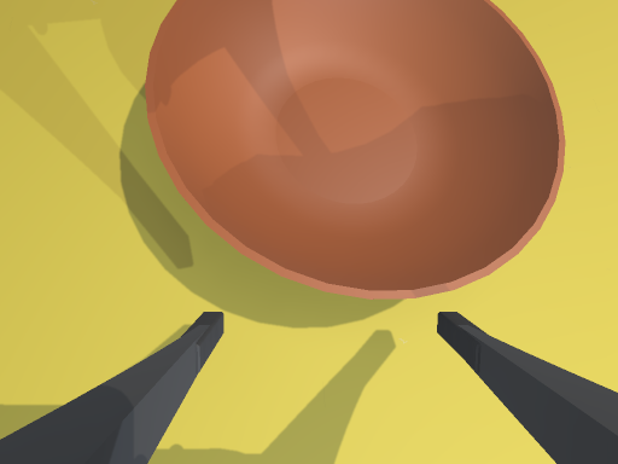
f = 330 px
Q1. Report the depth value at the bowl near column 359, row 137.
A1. 7 in

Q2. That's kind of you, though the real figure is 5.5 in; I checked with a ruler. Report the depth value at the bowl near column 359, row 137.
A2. 5.5 in

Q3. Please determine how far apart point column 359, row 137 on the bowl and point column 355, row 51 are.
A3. 1.7 in

